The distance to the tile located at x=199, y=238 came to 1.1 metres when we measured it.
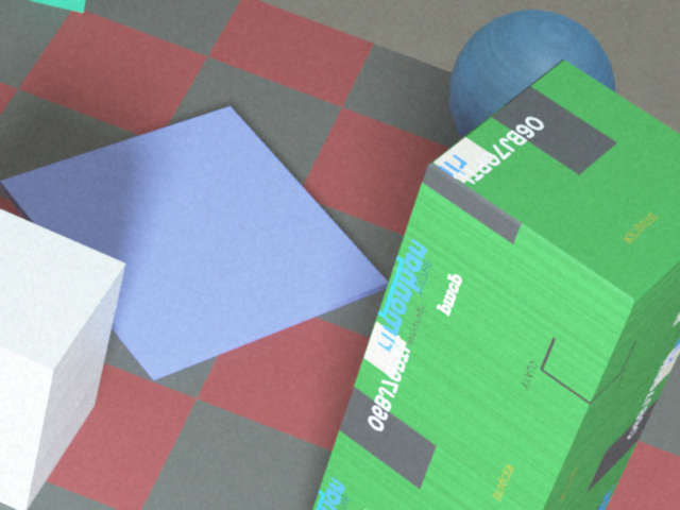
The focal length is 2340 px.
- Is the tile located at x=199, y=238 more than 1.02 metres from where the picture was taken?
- Yep.
